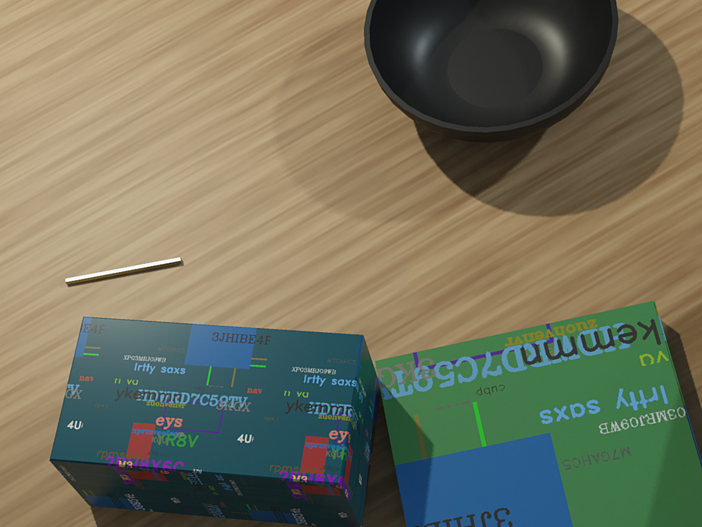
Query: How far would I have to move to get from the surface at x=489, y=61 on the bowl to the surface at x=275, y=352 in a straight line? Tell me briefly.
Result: Approximately 22.9cm.
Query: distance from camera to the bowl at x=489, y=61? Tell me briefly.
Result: 87cm, roughly.
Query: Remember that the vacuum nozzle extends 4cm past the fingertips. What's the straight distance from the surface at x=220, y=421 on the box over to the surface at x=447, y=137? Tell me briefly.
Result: About 22.1cm, straight-line.
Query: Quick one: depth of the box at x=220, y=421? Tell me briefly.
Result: The depth is 72.7cm.
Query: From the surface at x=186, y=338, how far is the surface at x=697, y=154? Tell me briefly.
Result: Roughly 28.5cm in a straight line.
